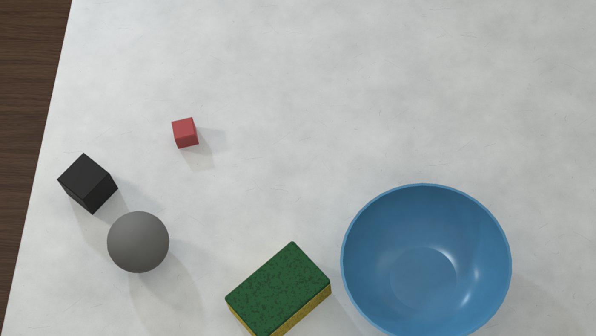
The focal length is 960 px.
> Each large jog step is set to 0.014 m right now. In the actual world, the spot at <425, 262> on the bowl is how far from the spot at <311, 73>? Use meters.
0.273 metres
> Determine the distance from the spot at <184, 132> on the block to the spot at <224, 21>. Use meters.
0.173 metres
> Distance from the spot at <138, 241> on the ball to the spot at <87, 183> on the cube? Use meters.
0.106 metres
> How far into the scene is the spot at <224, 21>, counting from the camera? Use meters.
1.192 metres
